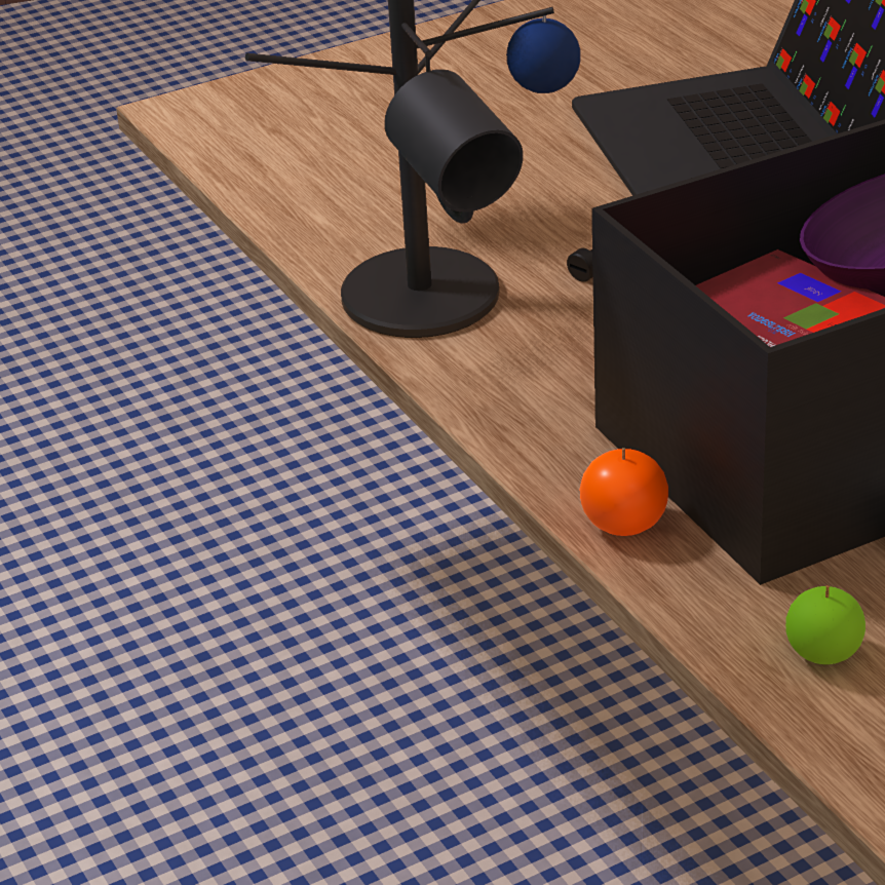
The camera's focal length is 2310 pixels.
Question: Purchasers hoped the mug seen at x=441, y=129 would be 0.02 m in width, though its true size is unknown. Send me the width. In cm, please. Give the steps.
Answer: Depth ~ 192.2 cm
Edge pixels: (415, 169), (491, 110)
Size in the image = sqrt((491 - 415)**2 + (169 - 110)**2) = 96 px
True size = depth * size in the image / focal length = 192.2 * 96 / 2310 = 8.0 cm
